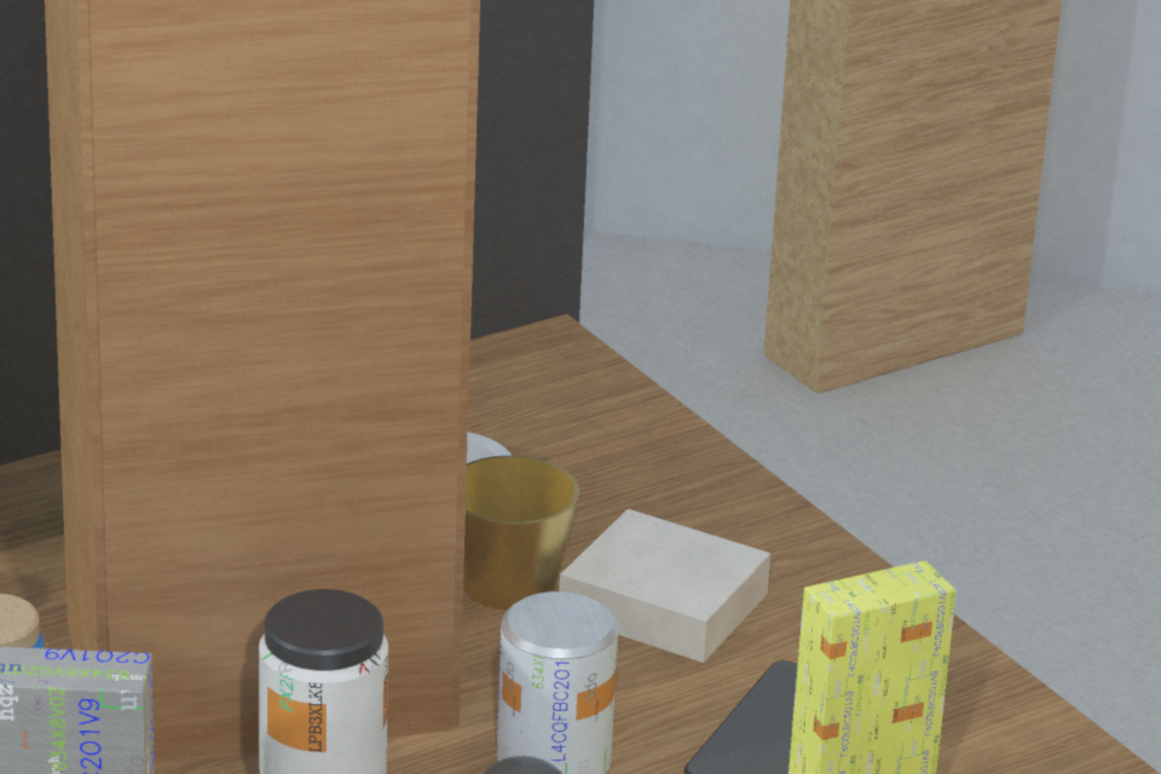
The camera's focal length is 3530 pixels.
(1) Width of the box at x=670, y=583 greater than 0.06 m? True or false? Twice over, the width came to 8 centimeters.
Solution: True
